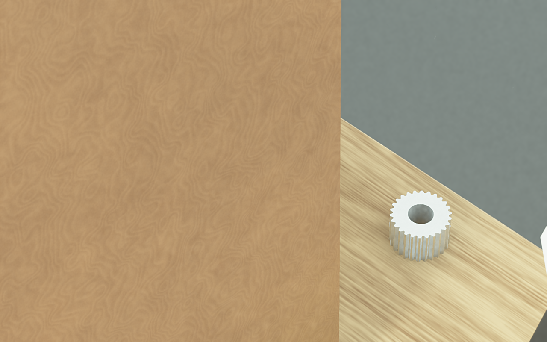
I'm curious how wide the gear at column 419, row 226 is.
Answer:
~3.3 centimetres
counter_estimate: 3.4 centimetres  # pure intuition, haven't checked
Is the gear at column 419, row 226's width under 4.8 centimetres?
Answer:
yep
